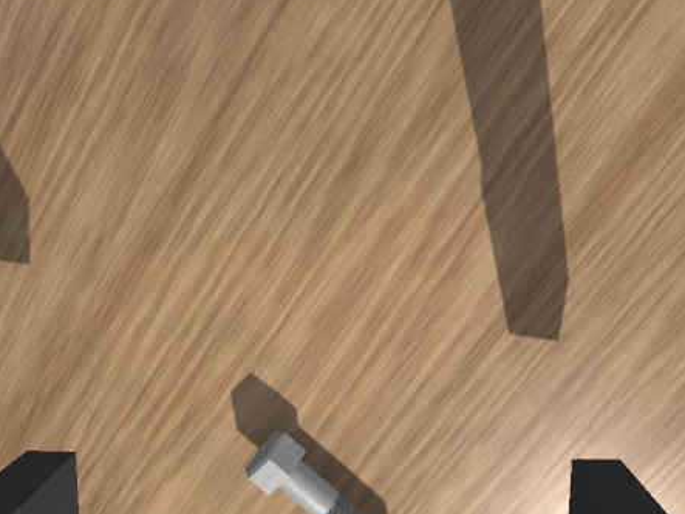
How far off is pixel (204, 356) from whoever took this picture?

6.7 in.

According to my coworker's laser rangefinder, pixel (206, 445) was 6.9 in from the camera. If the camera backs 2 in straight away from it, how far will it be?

8.9 in.

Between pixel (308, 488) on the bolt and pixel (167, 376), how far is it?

1.6 in.

